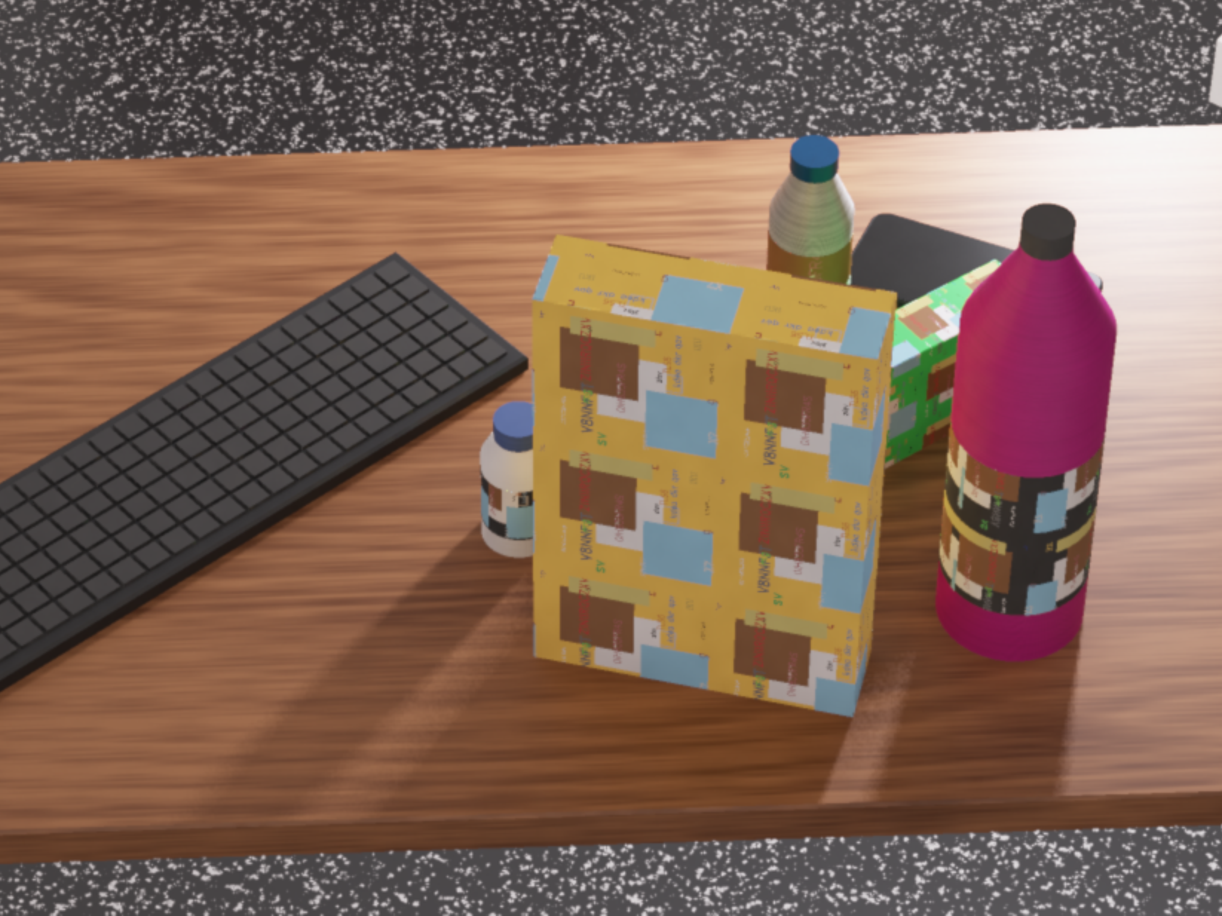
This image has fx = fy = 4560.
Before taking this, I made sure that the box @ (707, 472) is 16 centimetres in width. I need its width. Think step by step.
Real size = 16.0 cm (from the question)
There's nothing to calculate: the width is 16.0 cm.
